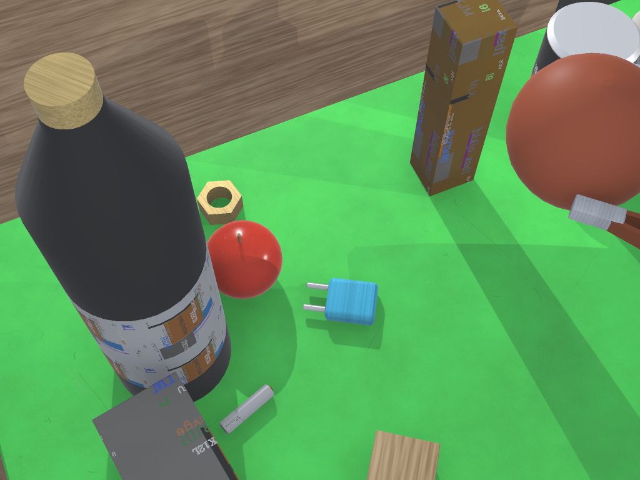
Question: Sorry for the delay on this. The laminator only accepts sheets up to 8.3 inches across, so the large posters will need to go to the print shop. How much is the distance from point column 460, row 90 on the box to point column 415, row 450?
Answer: Roughly 9.8 inches.

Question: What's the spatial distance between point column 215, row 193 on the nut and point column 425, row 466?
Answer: roughly 11.2 inches

